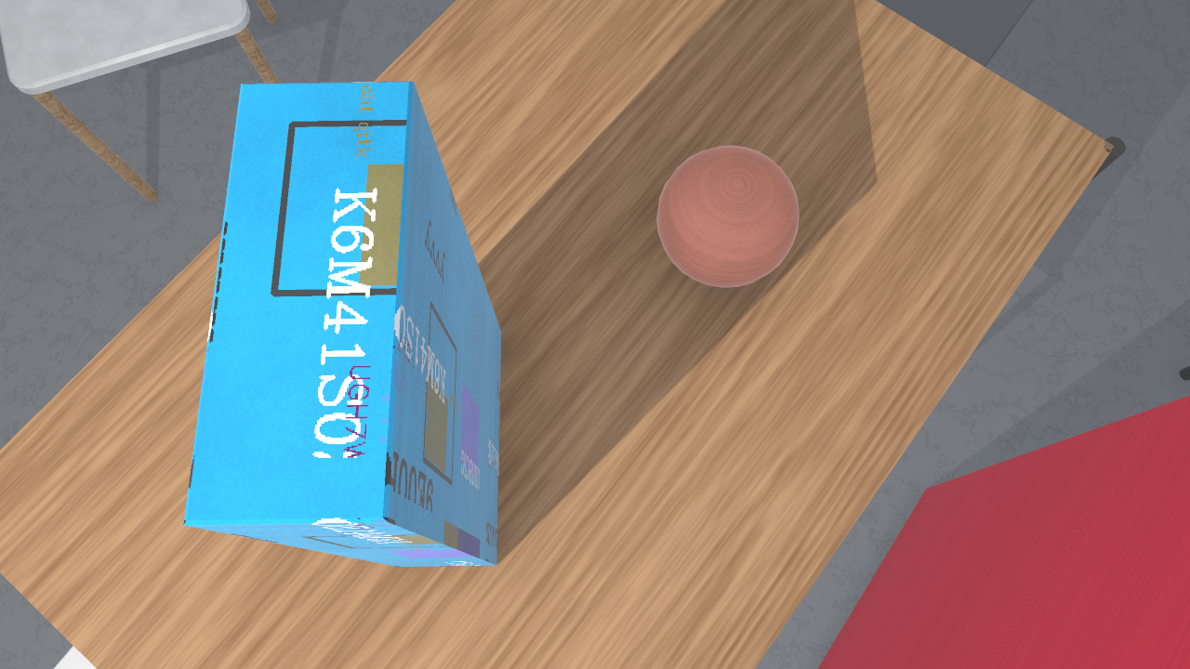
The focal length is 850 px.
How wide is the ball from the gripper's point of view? roughly 5.4 cm
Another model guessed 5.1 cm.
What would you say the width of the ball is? roughly 5.4 cm
